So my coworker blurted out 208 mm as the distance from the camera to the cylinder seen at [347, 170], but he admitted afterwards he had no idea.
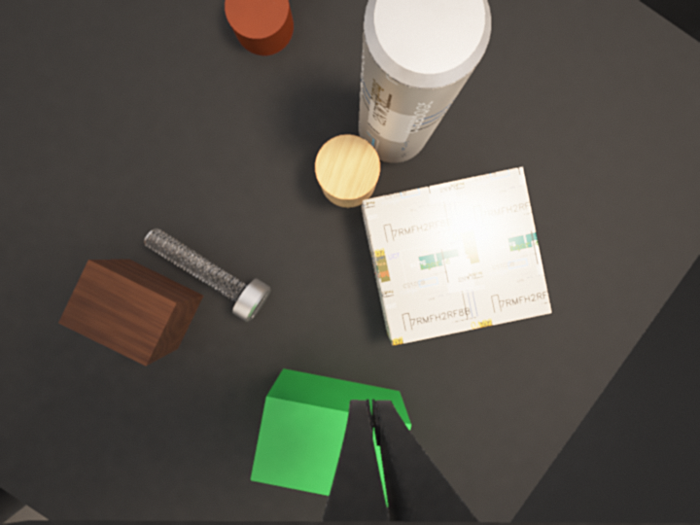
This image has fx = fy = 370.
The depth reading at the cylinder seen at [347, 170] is 244 mm.
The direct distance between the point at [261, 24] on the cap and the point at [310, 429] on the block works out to 276 mm.
